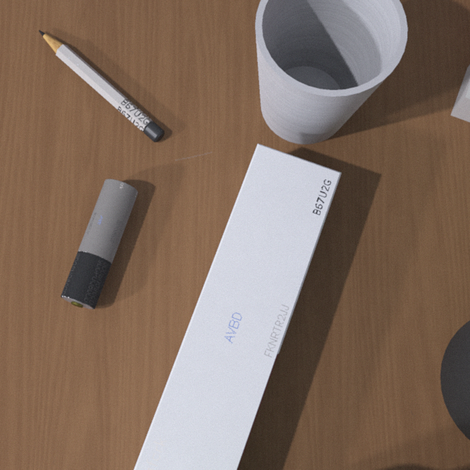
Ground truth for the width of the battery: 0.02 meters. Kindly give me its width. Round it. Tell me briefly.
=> I'll go with the given 0.02 meters.
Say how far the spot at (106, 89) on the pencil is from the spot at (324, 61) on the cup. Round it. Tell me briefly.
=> Straight line: 0.13 meters.
